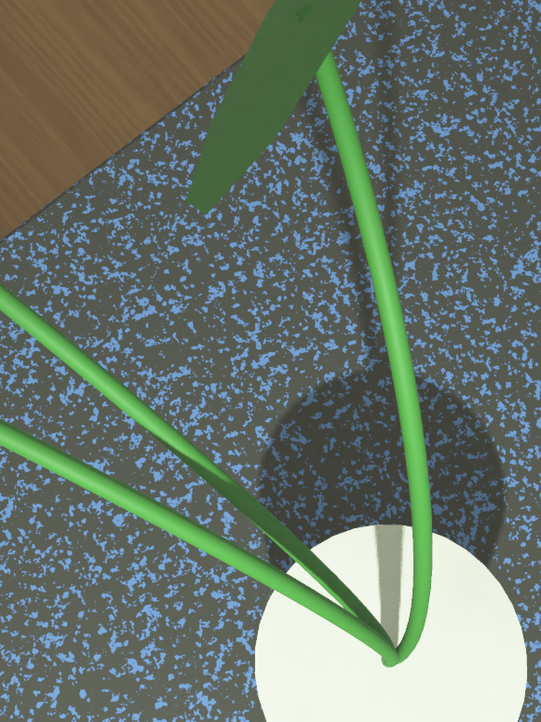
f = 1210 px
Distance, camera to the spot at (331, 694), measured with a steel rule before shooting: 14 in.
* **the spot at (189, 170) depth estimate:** 18.4 in
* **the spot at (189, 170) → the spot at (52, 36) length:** 28.1 in
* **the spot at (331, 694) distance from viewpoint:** 14 in
